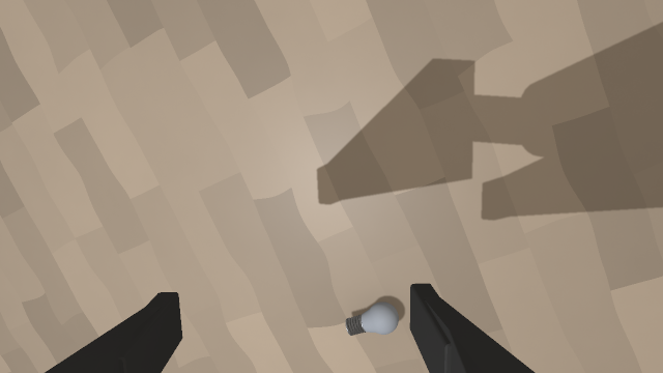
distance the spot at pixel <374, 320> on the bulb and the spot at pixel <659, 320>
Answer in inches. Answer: 6.5
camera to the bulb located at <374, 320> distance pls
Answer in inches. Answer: 9.7
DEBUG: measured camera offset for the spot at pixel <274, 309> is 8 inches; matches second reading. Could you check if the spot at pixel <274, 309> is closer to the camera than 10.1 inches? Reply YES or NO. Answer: YES
